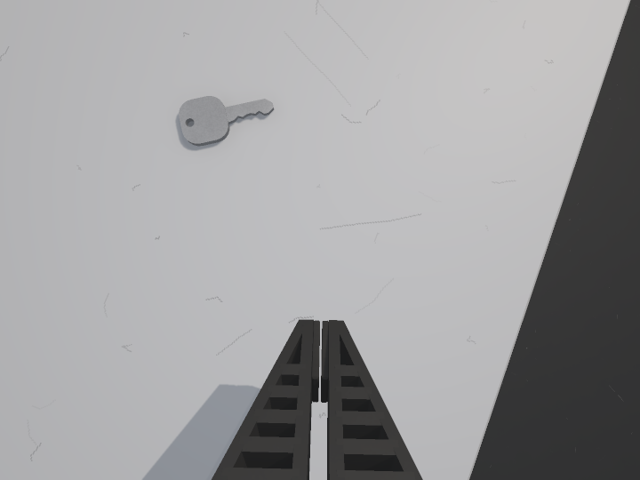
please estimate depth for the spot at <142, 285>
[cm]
The z-distance from the camera to the spot at <142, 285> is 16.2 cm.
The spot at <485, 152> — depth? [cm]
The distance from the camera to the spot at <485, 152> is 17.3 cm.
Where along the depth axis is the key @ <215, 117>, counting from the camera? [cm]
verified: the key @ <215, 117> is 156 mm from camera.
The key @ <215, 117> is at a depth of 15.6 cm.
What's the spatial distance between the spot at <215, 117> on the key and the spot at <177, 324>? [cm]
Between the spot at <215, 117> on the key and the spot at <177, 324>, the distance is 8.9 cm.
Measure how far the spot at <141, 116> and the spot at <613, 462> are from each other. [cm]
The Euclidean distance from the spot at <141, 116> to the spot at <613, 462> measures 108.9 cm.
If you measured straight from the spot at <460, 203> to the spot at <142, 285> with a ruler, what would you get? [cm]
The 3D distance between the spot at <460, 203> and the spot at <142, 285> comes to 14.2 cm.
